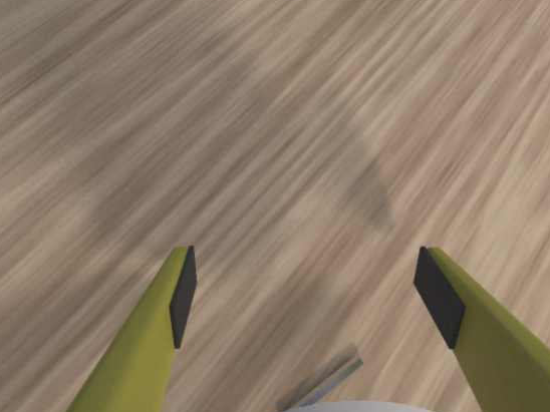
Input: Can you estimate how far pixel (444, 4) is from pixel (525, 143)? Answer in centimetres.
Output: That's roughly 9.5 centimetres.
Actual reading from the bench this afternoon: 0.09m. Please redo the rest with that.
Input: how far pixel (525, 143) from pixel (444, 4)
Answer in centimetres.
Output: Straight line: 9 centimetres.
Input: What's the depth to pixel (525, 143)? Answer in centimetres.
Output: 19.8 centimetres.
